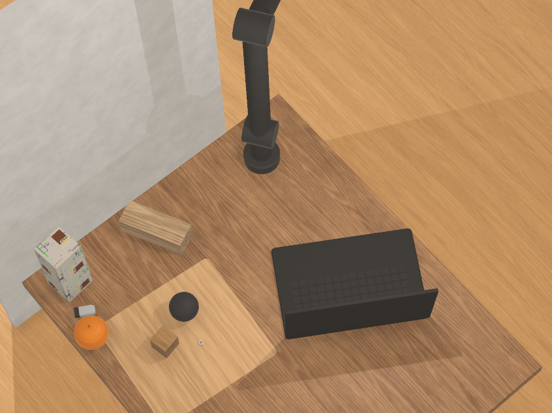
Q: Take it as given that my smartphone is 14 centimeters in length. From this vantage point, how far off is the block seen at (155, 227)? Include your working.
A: True size ~ 16.4 cm
Edge pixels: (122, 213), (188, 240)
Apparent size = sqrt((188 - 122)**2 + (240 - 213)**2) = 71 px
Focal length ~ 1480 px
Depth = focal length * true size / apparent size = 1480 * 16.4 / 71 = 341.9 cm
